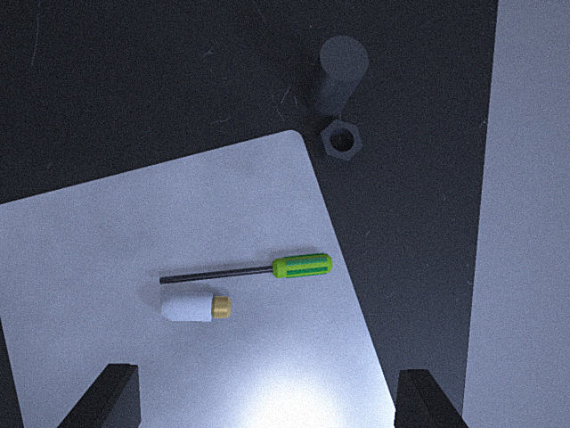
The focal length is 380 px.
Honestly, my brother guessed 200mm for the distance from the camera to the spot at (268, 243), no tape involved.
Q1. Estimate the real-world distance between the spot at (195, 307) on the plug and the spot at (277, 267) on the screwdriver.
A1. ~66mm

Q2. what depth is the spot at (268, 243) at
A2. ~304mm

